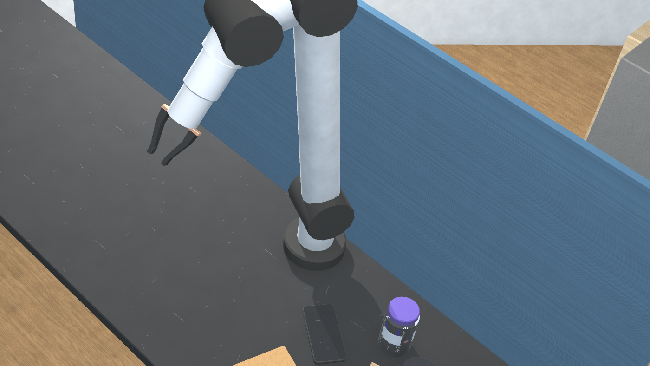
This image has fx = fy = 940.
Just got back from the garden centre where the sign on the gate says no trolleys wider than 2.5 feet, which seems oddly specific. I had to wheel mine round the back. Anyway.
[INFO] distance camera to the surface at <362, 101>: 7 feet
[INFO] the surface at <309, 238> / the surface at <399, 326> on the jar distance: 1 foot
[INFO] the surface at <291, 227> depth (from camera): 7 feet
